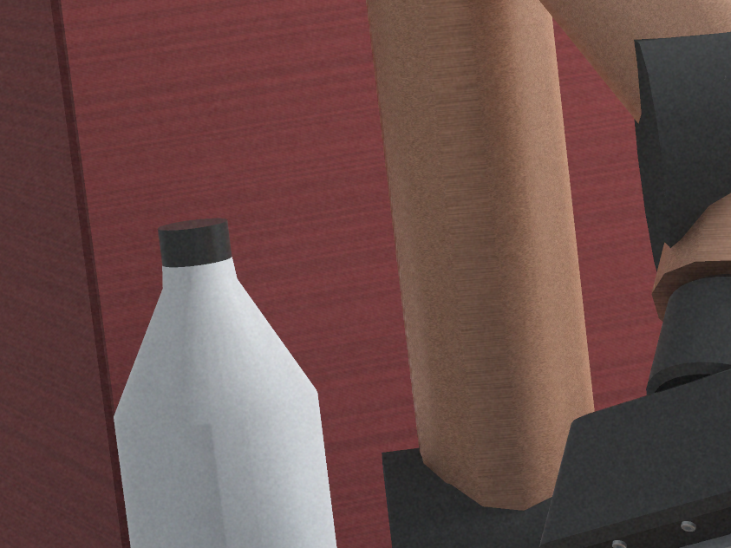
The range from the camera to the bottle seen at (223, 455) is 1.62 m.
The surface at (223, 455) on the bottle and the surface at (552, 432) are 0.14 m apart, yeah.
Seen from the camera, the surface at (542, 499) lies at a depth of 1.45 m.
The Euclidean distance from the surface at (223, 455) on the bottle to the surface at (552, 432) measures 0.14 m.
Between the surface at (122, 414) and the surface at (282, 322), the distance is 0.1 m.
